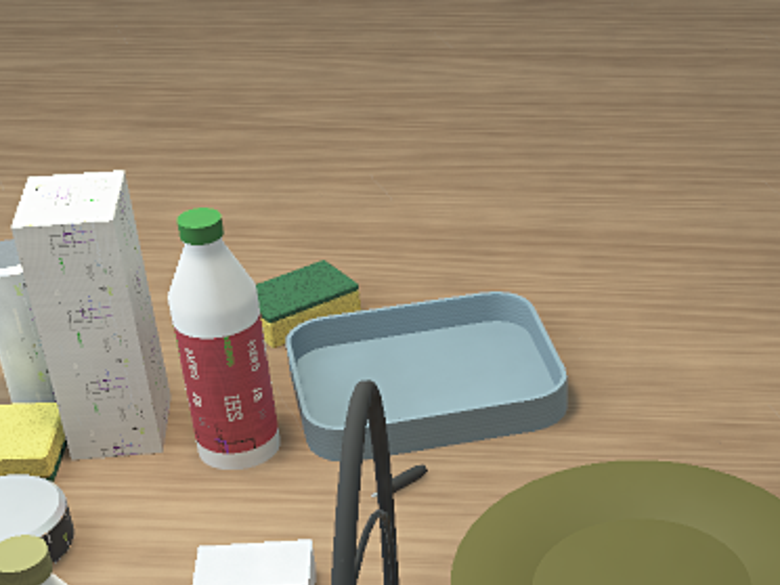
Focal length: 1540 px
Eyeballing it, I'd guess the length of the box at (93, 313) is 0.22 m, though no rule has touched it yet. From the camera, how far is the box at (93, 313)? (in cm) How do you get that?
True size ~ 20.9 cm
Edge pixels: (62, 175), (120, 456)
Apparent size = sqrt((120 - 62)**2 + (456 - 175)**2) = 287 px
Depth = focal length * true size / apparent size = 1540 * 20.9 / 287 = 112.1 cm
